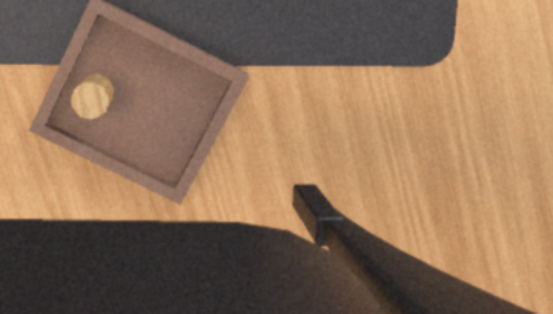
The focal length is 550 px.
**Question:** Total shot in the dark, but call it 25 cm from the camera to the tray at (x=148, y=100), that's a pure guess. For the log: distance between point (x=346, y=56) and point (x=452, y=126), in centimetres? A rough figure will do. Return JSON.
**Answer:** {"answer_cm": 7}

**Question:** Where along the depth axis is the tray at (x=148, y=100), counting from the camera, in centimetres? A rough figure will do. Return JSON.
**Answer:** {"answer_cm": 29}

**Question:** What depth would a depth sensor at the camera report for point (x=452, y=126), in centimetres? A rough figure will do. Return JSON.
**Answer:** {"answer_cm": 33}

